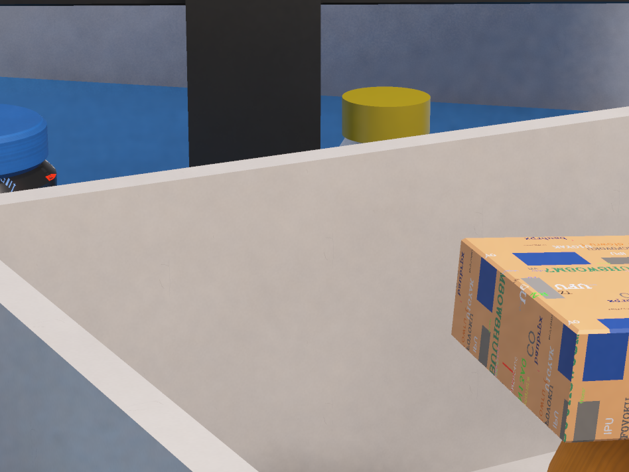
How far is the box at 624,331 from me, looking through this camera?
43 centimetres.
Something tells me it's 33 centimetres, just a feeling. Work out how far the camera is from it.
43 centimetres.
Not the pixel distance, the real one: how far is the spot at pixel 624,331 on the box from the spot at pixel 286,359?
17 centimetres.
